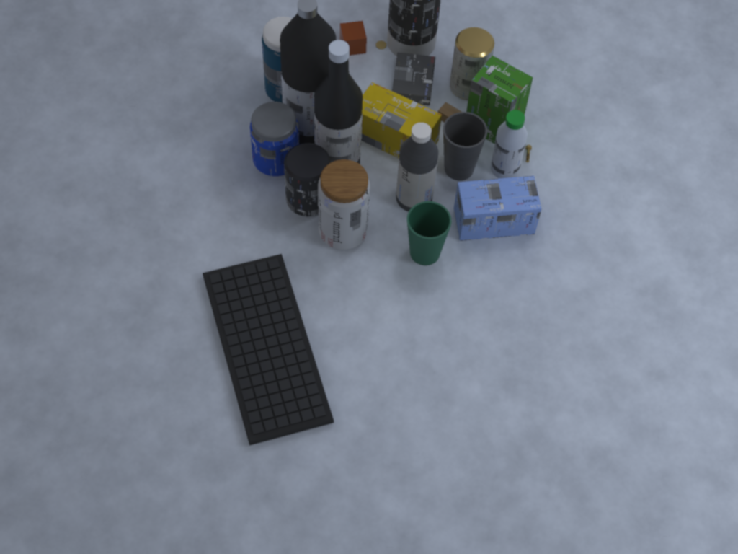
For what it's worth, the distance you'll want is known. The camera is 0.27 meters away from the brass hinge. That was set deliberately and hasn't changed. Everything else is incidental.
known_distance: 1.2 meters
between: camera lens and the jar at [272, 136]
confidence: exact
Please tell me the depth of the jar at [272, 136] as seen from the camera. 1.2 meters
